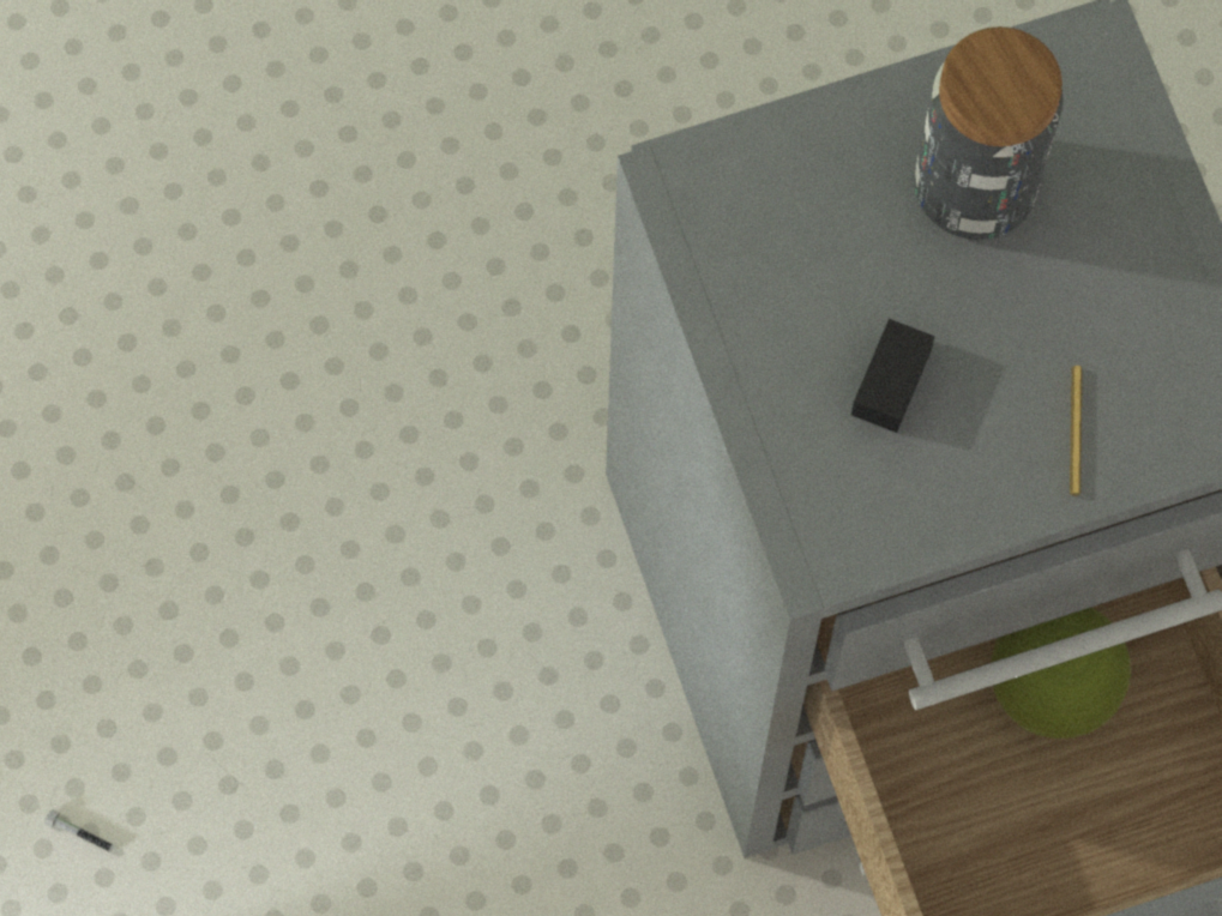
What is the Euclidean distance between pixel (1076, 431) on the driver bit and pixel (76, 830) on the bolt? Approximately 76 cm
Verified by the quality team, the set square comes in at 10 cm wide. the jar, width Approximately 6 cm
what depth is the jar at Approximately 193 cm
